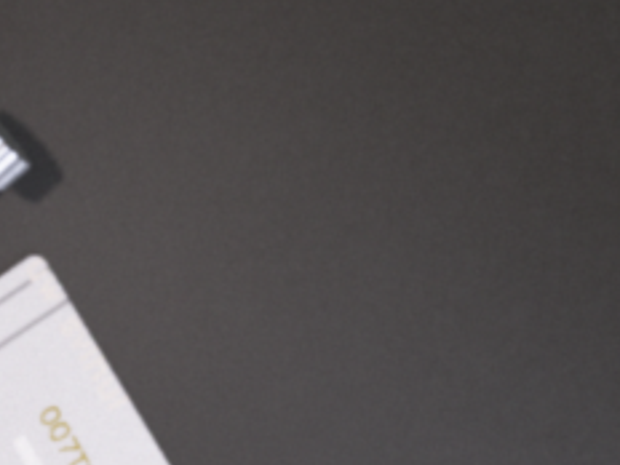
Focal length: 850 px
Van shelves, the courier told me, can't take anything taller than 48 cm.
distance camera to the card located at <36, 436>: 19 cm
